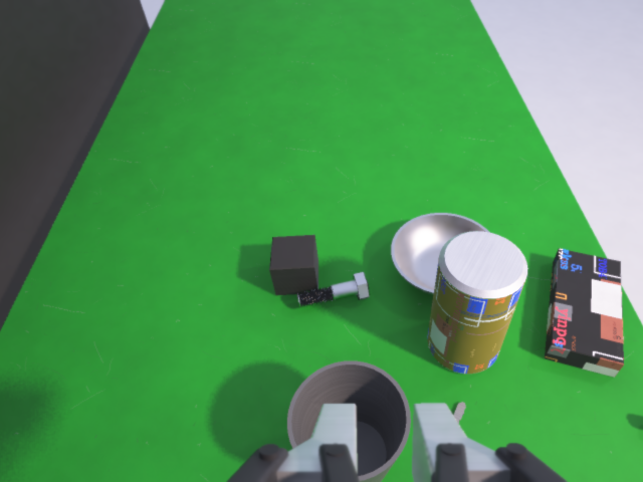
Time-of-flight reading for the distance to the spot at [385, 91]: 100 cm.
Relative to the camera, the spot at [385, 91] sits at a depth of 100 cm.
